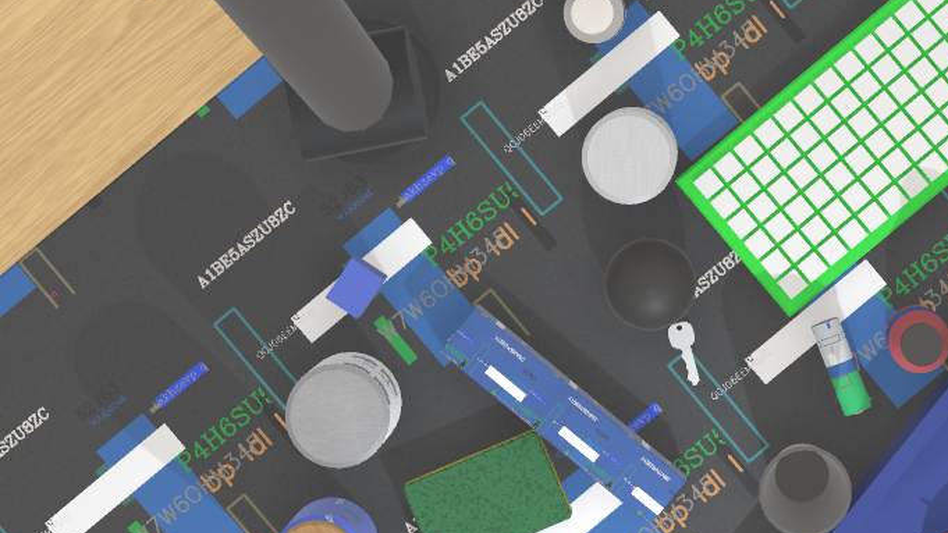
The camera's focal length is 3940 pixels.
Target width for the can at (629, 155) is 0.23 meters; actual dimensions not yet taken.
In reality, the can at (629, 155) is 0.07 meters wide.
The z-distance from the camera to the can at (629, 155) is 2.75 meters.
